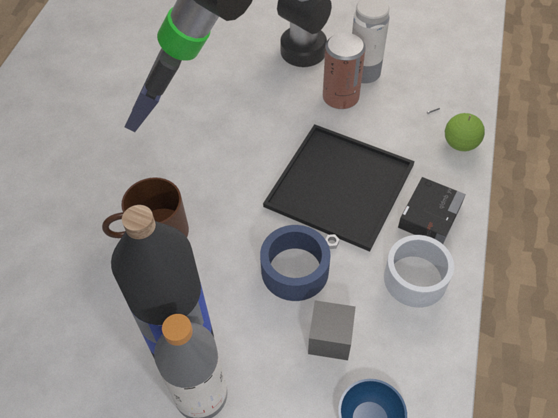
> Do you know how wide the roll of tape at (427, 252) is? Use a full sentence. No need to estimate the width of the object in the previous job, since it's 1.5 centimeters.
The roll of tape at (427, 252) has a width of 8.9 centimeters.
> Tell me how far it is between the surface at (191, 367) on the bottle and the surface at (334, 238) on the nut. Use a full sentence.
Taking depth into account, the surface at (191, 367) on the bottle and the surface at (334, 238) on the nut are 35.3 centimeters apart.
